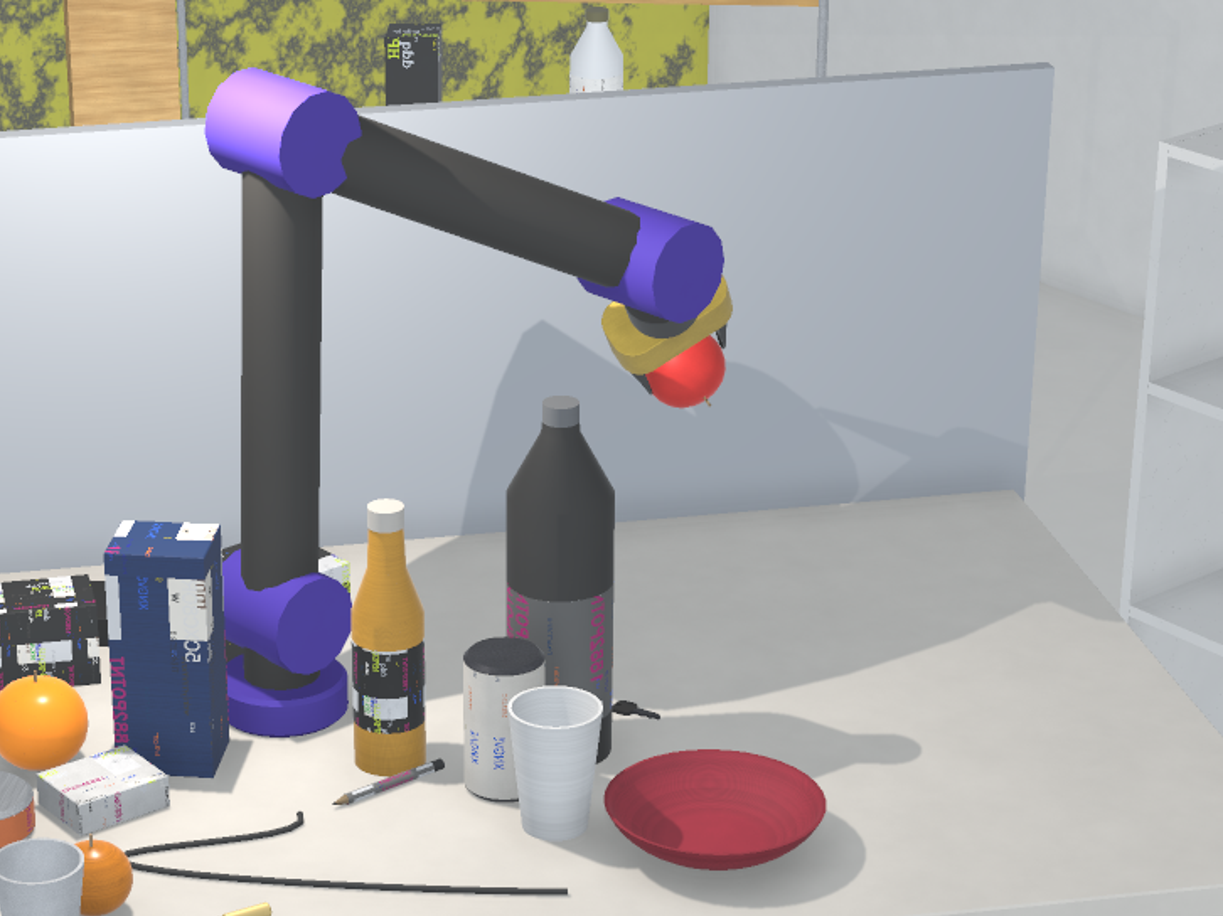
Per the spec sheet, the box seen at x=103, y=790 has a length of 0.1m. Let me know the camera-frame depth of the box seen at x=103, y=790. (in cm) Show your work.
Real span ≈ 10.0 cm (as stated)
Opposite edges: (46, 808), (158, 771)
Span in pixels = √((158 − 46)² + (808 − 771)²) = 118 px
Focal length ≈ 3410 px
Distance from the camera = focal length × real span / span in pixels = 3410 × 10.0 / 118 = 289.0 cm
